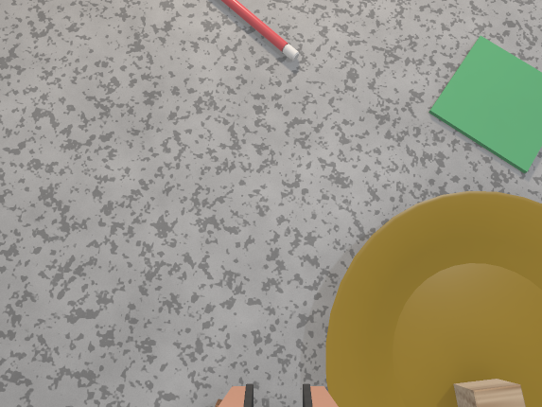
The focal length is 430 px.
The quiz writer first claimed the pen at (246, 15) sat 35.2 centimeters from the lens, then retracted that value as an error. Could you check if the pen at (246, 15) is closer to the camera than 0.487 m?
yes
